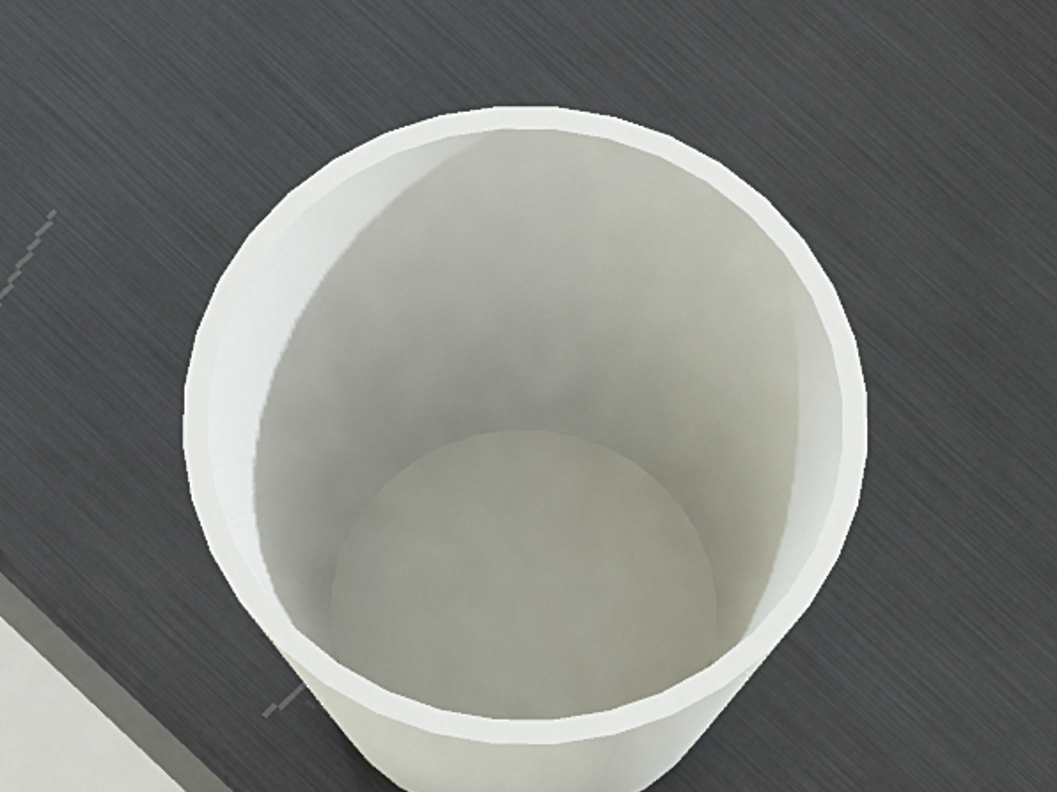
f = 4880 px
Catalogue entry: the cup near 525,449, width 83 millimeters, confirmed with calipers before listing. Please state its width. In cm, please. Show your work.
Actual size = 8.3 cm (from the question)
No estimate is needed, so the answer is 8.3 cm.
